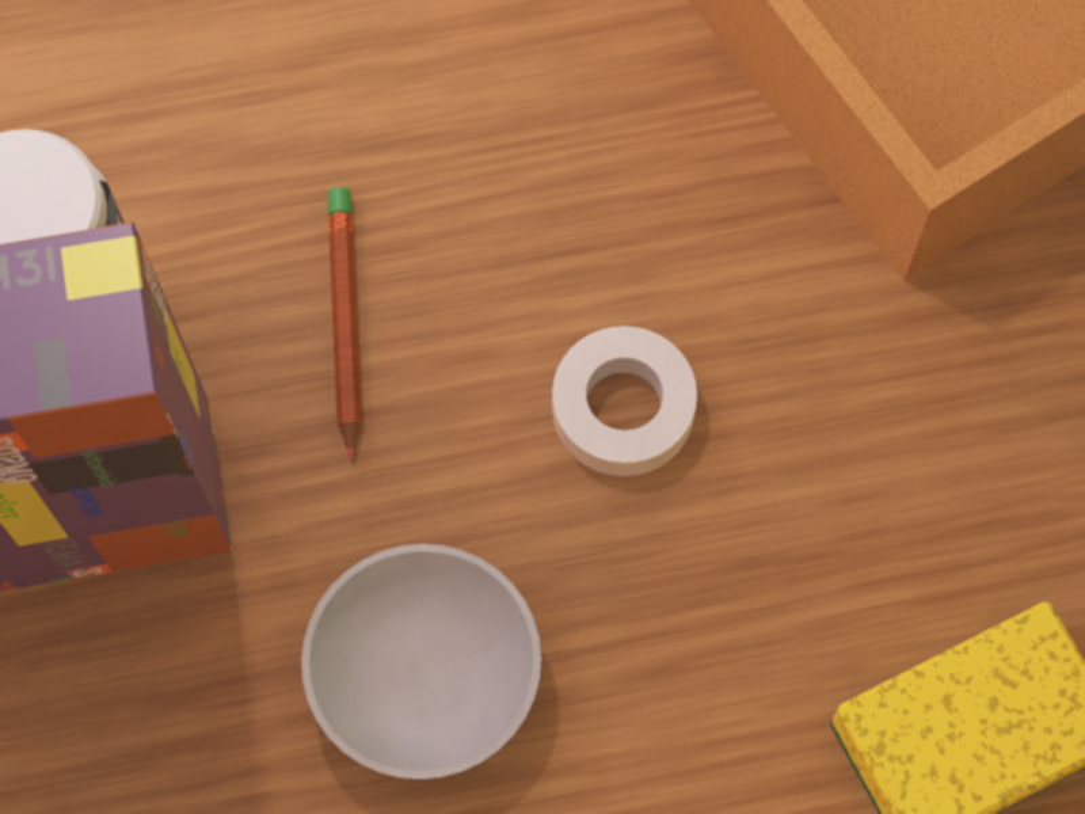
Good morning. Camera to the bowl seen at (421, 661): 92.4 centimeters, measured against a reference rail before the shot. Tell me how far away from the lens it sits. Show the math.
Distance from the camera = 92.4 cm (your figure)
No estimate is needed, so the answer is 92.4 cm.
